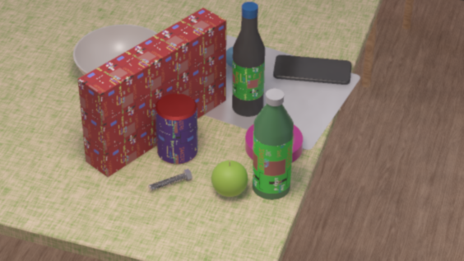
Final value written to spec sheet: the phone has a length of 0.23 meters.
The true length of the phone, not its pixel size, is 0.23 meters.
